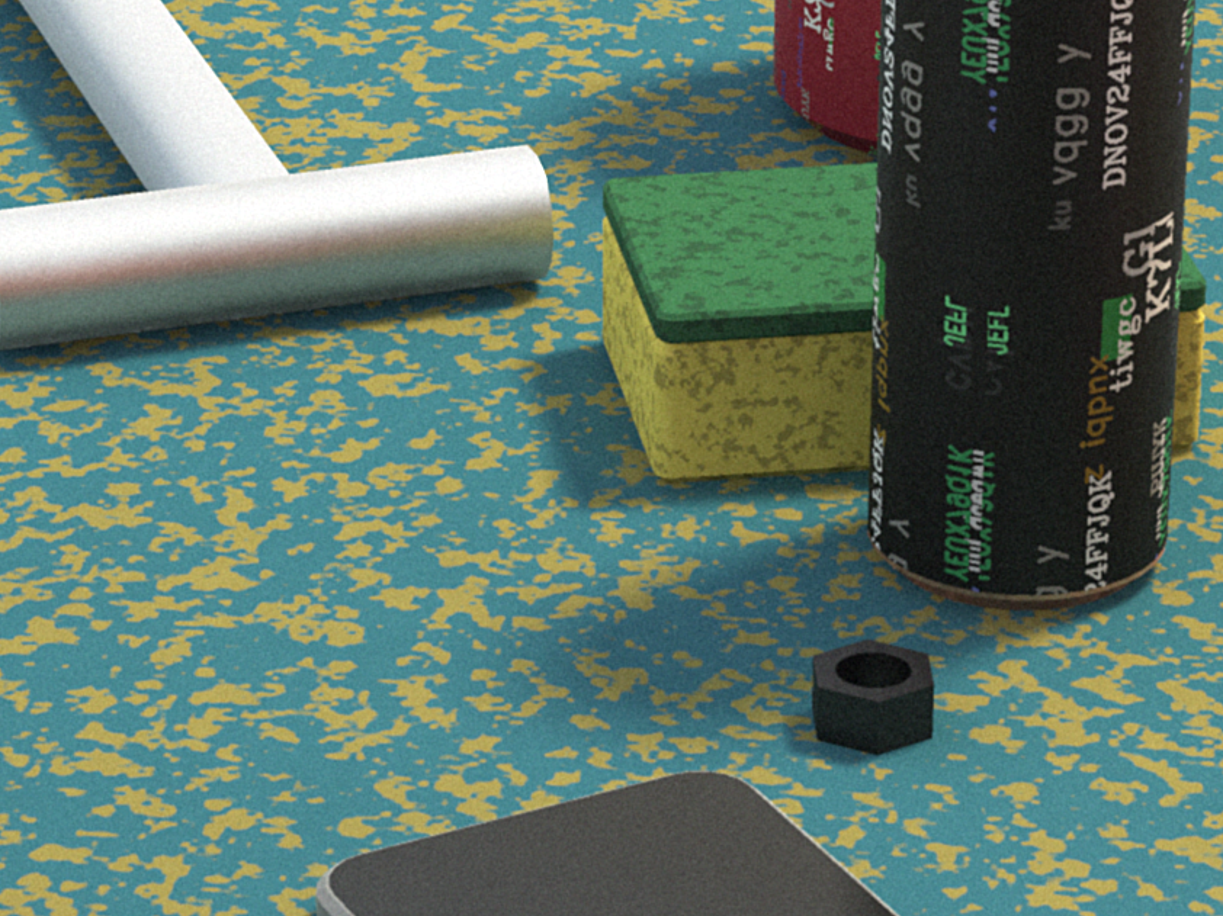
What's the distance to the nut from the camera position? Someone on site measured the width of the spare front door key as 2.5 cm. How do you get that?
True size: about 2.0 cm
Endpoints: (812, 696), (933, 696)
Size in pixels = 933 - 812 = 121 px
Focal length: about 5240 px
Depth = focal length * true size / size in pixels = 5240 * 2.0 / 121 = 86.6 cm
